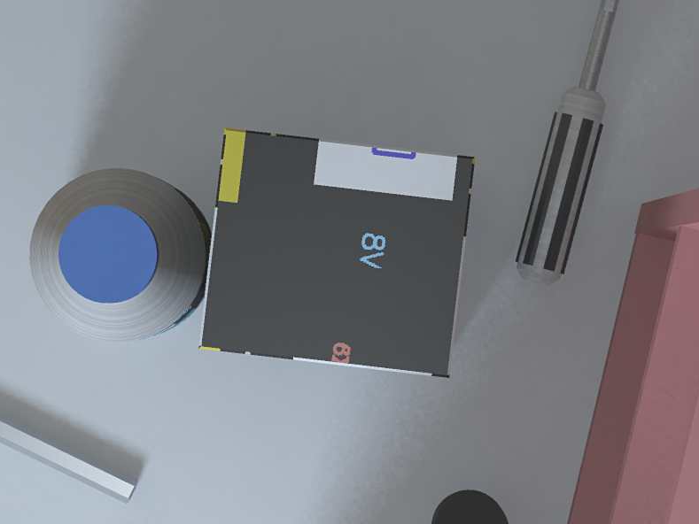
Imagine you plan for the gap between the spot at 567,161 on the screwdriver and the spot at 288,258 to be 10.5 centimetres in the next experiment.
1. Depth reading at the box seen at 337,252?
107.1 centimetres, roughly.
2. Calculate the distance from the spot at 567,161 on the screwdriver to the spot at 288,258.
Just about 14.4 centimetres.
